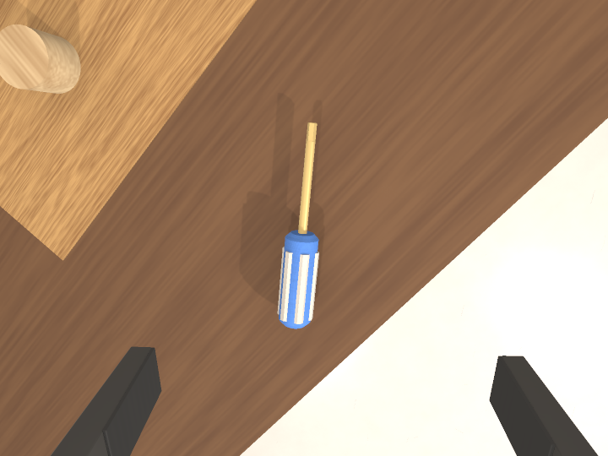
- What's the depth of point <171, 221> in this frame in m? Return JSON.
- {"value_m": 0.264}
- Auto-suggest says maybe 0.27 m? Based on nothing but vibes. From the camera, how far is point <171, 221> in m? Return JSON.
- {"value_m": 0.264}
